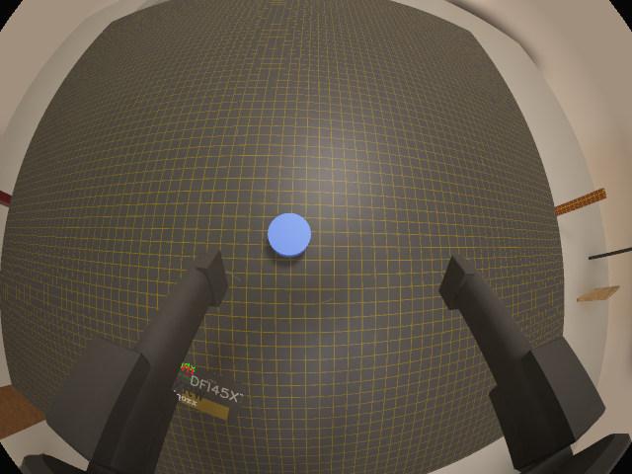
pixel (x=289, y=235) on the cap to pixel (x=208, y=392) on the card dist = 7 inches.
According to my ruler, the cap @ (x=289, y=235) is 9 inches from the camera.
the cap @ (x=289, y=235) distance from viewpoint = 9 inches.
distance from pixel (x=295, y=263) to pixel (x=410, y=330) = 6 inches.
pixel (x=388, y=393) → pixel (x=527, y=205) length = 16 inches.
